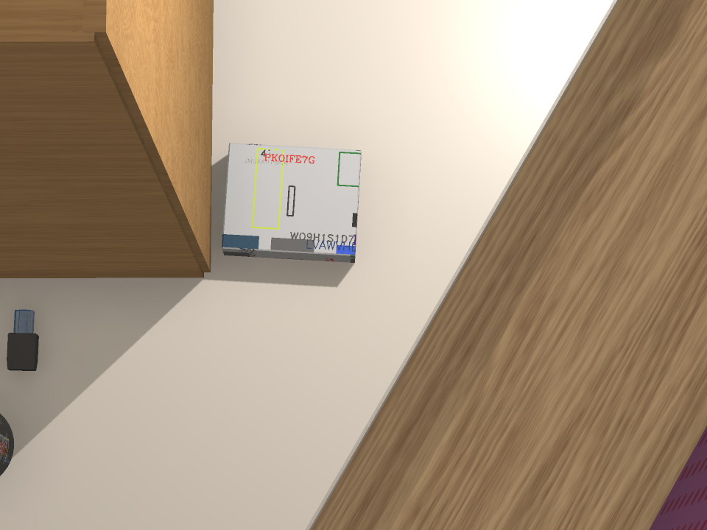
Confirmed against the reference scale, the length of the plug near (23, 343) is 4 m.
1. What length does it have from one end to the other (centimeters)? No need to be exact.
About 4 cm, going by the photo. Is 4 m a typo?
